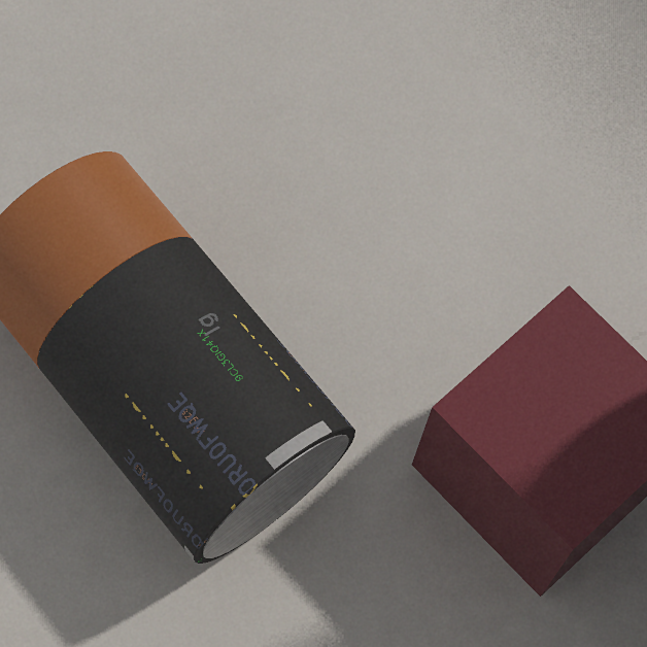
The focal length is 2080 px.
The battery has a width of 0.032 meters.
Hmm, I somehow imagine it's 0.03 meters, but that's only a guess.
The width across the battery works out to 0.032 meters.
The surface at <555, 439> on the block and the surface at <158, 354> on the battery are 0.063 meters apart.
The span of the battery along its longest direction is 0.067 meters.
